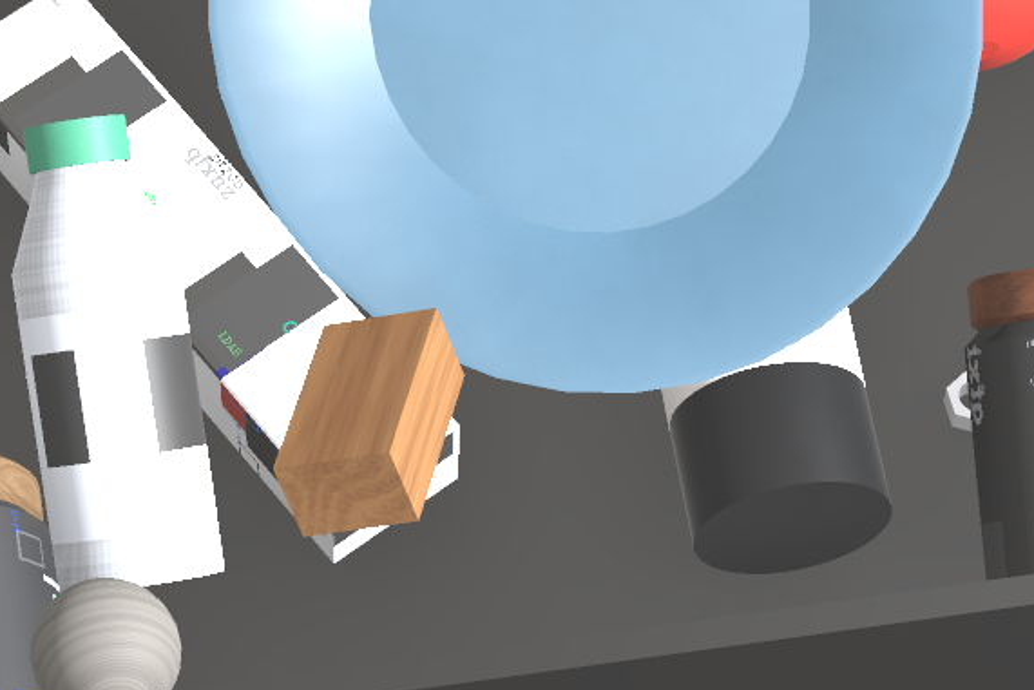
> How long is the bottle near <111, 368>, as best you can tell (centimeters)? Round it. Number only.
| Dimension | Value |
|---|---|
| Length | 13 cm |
13
